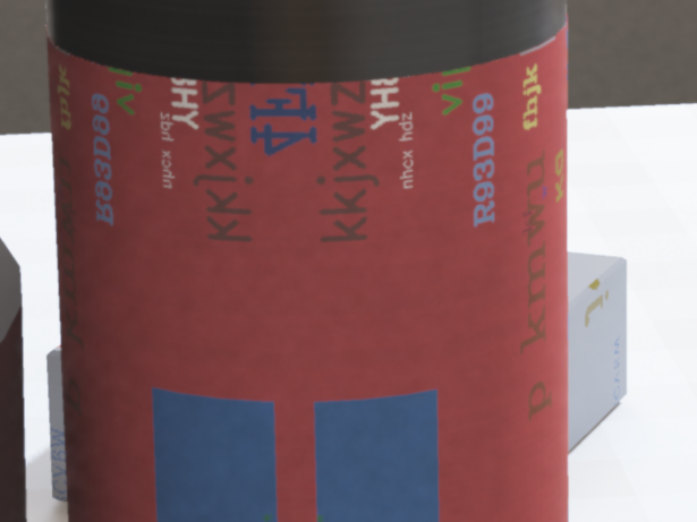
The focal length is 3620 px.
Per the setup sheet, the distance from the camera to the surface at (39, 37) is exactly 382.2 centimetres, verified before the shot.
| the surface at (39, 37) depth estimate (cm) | 382.2 |
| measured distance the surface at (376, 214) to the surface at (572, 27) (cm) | 339.1 |
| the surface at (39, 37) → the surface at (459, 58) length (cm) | 340.4 |
